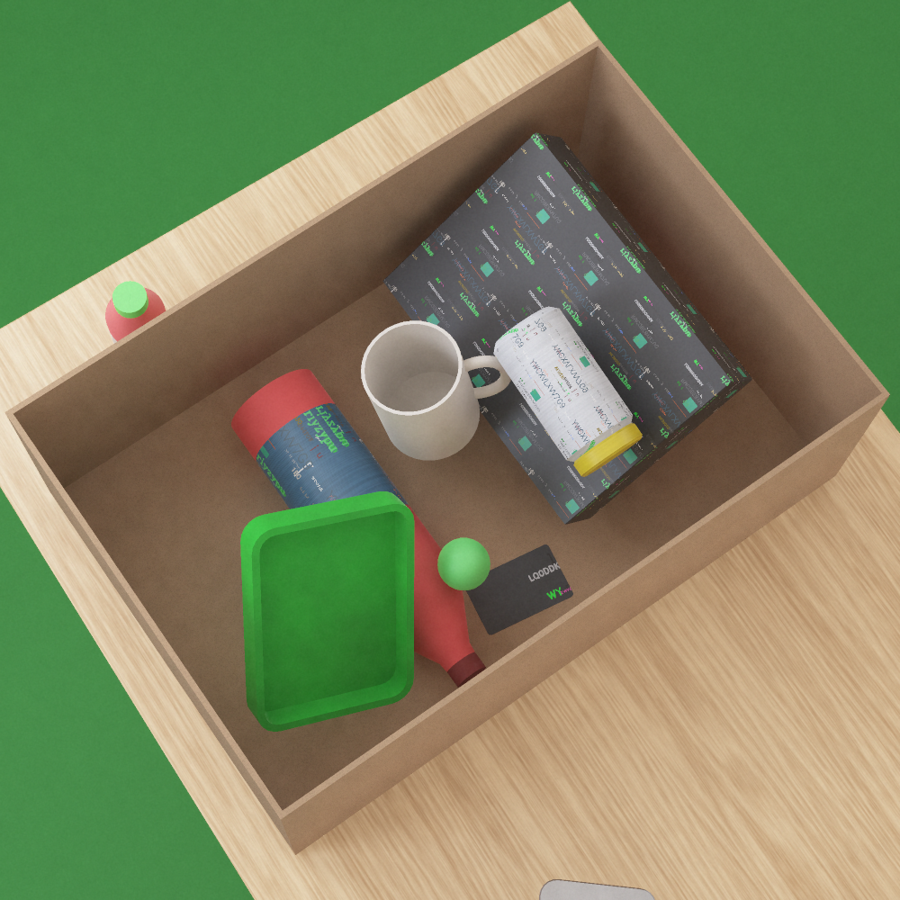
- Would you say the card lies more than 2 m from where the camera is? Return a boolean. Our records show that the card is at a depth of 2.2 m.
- true
